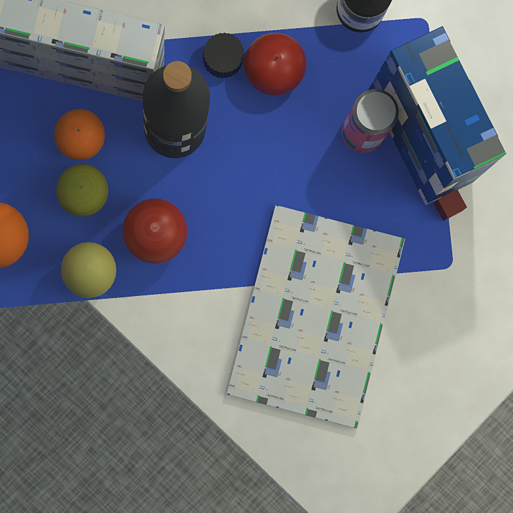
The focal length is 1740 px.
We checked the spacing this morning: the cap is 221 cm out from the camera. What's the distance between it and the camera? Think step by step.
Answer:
Distance from the camera ≈ 221.0 cm (given)
No estimate is needed, so the answer is 221.0 cm.
